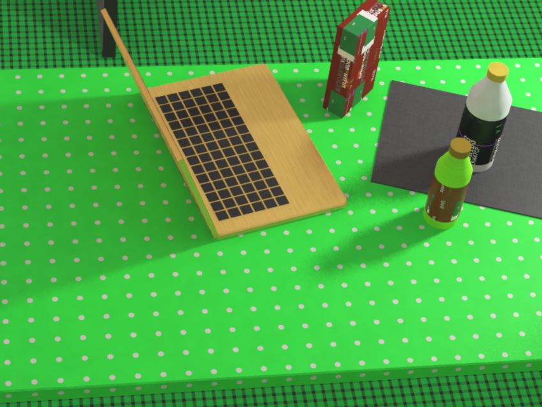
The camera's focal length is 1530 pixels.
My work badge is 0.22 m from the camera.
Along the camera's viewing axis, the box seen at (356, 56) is 2.29 m out.
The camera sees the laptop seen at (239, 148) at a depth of 2.29 m.
